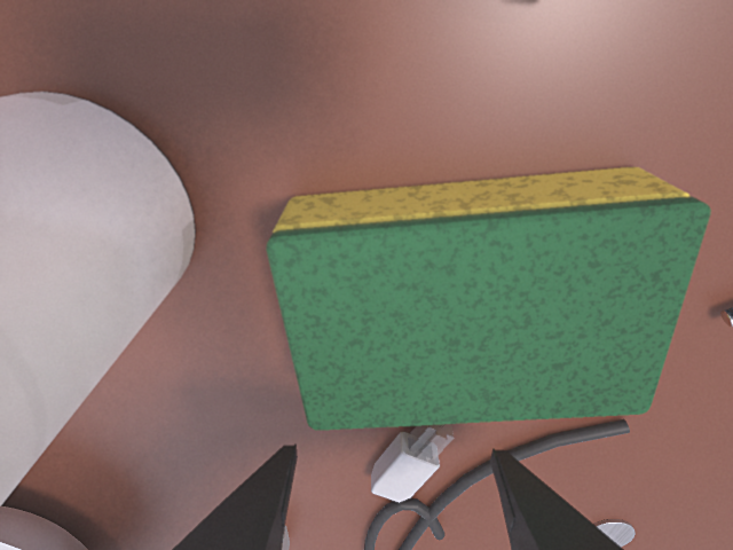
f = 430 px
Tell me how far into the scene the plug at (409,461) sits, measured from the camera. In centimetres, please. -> 17 centimetres
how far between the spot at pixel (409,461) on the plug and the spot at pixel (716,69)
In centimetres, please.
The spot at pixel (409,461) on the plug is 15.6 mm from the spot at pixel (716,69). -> I think there's been a mix-up: it looks like 15.6 centimetres, not 15.6 mm.
